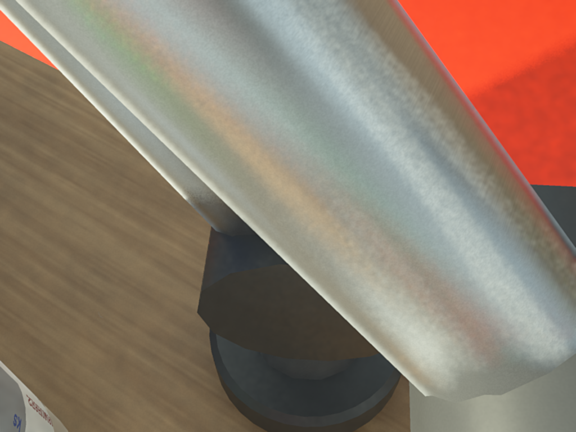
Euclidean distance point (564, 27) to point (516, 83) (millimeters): 241
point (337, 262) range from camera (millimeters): 163
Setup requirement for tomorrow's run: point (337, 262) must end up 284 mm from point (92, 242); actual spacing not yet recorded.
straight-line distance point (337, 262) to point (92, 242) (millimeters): 312
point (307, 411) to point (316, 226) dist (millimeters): 211
